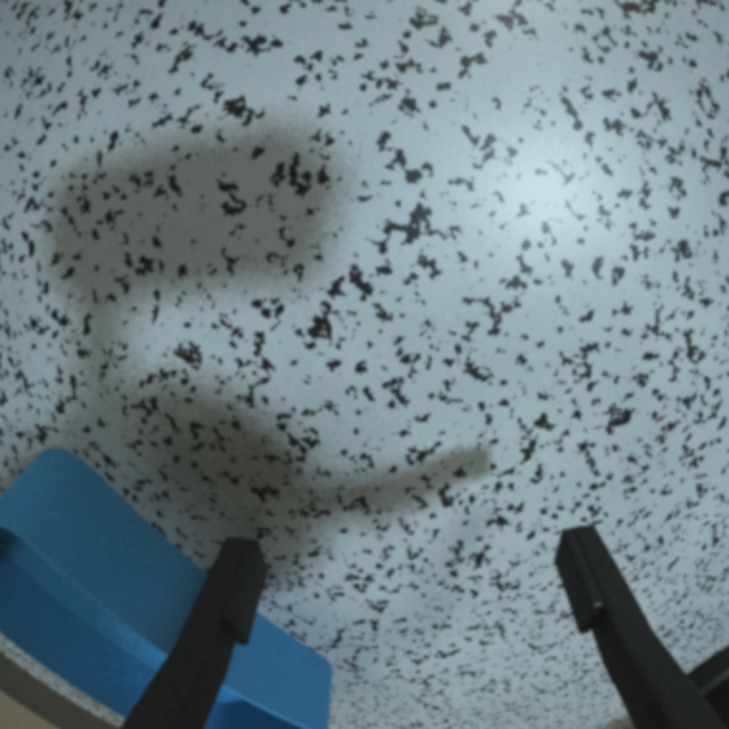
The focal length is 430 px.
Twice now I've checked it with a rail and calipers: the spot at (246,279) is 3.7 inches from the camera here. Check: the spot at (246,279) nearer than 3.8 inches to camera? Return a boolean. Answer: true
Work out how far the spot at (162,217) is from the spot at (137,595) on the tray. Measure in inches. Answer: 4.1 inches
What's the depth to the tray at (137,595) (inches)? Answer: 4 inches
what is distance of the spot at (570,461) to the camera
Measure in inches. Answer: 4.3 inches
